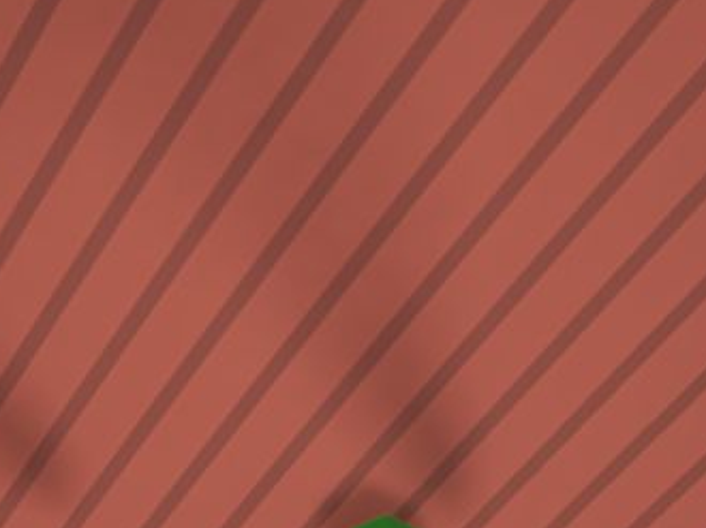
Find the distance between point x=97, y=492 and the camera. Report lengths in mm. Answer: 142mm
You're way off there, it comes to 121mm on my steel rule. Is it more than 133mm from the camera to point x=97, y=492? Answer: no
